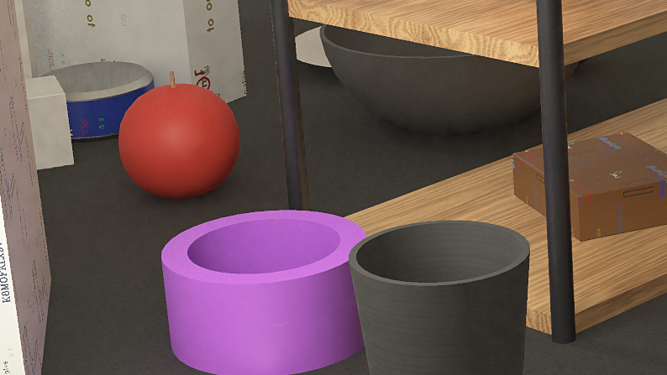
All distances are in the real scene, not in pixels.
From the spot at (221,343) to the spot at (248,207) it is 24cm.
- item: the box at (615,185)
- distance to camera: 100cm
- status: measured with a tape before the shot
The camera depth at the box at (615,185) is 100cm.
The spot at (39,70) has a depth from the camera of 138cm.
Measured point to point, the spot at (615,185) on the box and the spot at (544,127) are 14cm apart.
